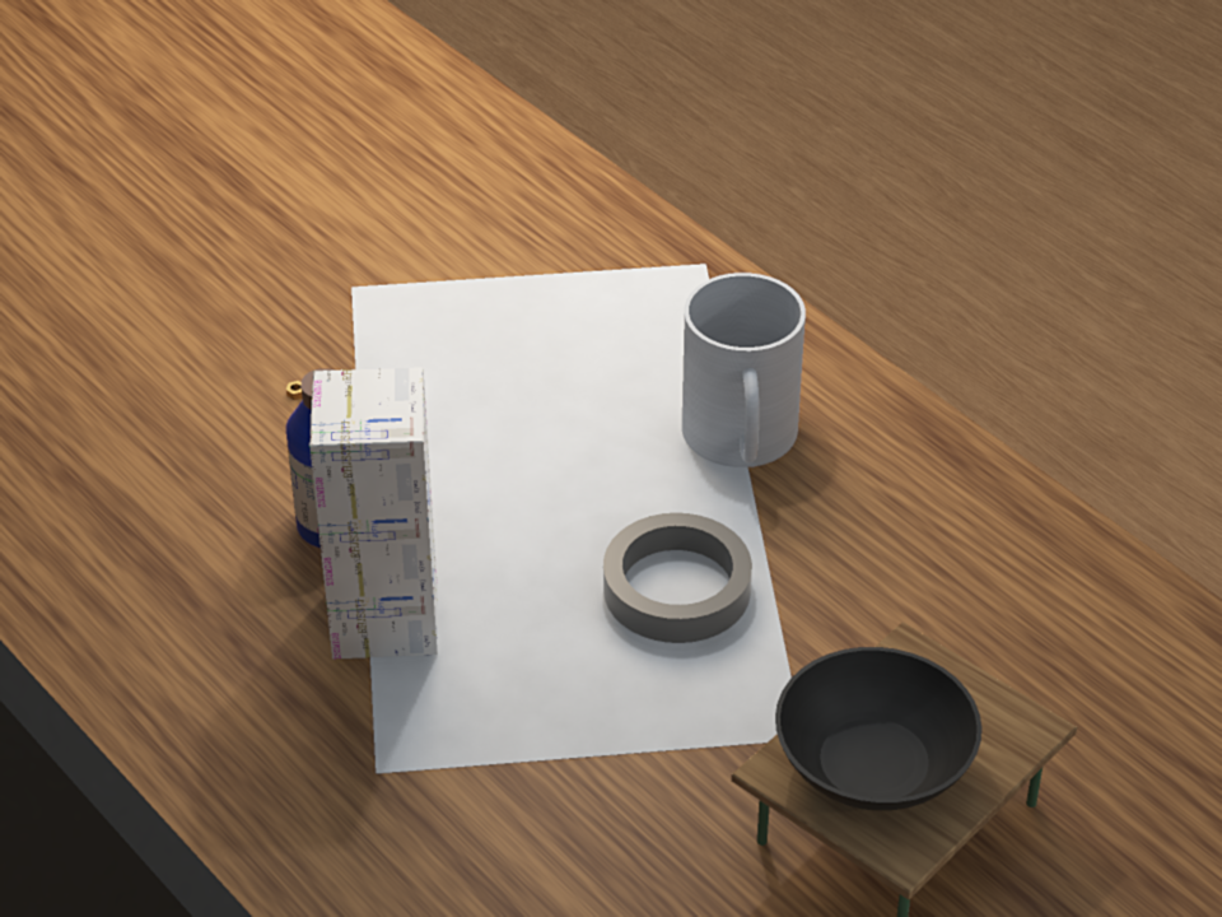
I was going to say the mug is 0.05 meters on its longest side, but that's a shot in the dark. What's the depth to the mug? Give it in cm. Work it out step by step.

Physical size ≈ 13.9 cm
Endpoints: (741, 466), (745, 273)
Apparent size = √((745 − 741)² + (466 − 273)²) = 193 px
Focal length ≈ 2640 px
Distance from the camera = focal length × physical size / apparent size = 2640 × 13.9 / 193 = 190.1 cm
